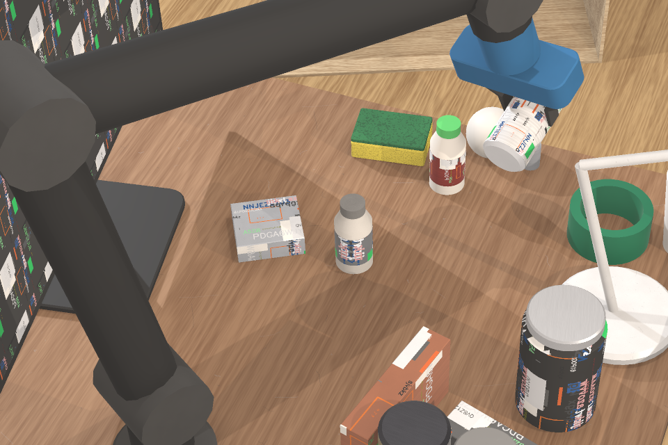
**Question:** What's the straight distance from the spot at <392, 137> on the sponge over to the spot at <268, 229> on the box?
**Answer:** Approximately 8.7 inches

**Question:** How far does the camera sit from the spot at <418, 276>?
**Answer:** Approximately 70 inches

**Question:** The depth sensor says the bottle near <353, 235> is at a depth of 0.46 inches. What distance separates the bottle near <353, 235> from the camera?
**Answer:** Roughly 68.3 inches. The 0.46 inches figure must have the wrong number or unit.

